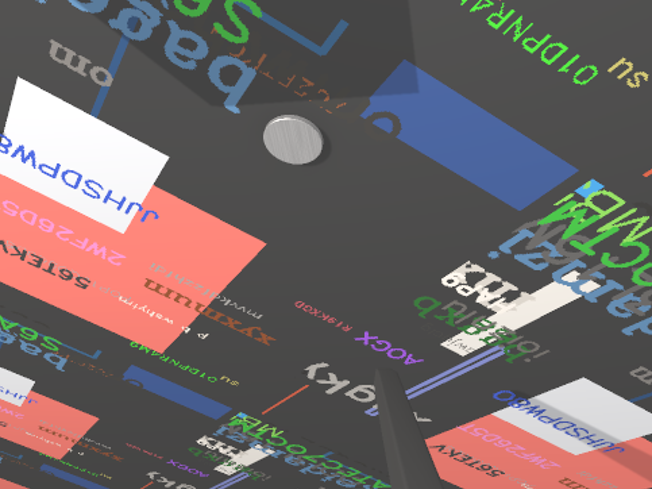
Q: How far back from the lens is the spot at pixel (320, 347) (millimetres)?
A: 300
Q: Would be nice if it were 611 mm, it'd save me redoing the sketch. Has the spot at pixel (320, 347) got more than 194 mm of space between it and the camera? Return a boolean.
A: true
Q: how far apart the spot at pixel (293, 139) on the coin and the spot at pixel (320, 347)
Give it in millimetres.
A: 124
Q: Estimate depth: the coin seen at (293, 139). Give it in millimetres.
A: 203
